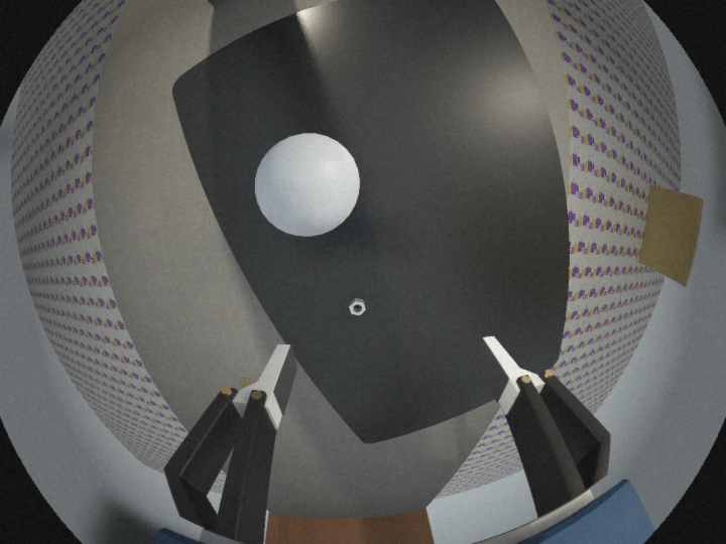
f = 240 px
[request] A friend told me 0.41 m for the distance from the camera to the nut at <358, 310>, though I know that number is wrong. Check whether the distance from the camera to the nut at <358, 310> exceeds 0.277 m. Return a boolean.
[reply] false
